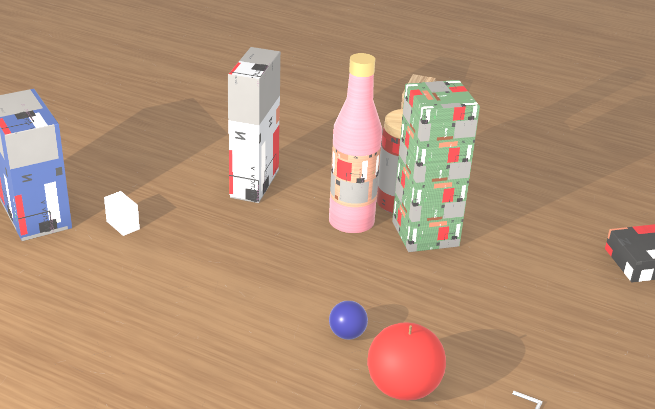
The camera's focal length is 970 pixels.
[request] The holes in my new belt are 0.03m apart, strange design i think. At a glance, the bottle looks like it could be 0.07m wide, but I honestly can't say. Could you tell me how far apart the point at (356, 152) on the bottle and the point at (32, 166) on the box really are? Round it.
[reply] approximately 0.39m
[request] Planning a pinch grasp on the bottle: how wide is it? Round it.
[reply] approximately 0.06m
